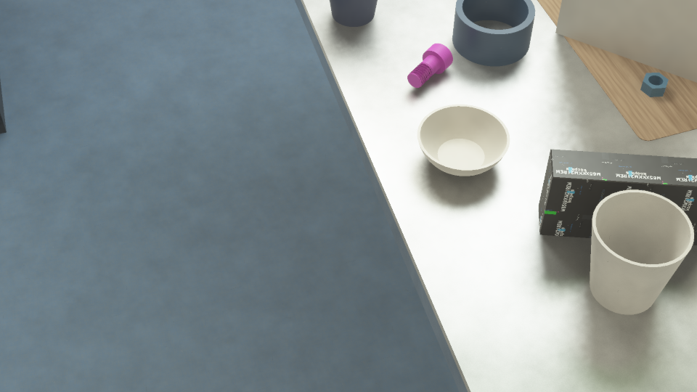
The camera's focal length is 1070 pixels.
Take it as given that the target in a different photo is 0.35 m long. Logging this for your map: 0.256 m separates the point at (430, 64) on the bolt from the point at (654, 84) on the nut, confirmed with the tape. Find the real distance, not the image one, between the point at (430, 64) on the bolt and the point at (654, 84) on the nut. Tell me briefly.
0.256 m, as you mentioned.
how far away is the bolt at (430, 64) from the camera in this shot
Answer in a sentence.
That's 1.194 m.
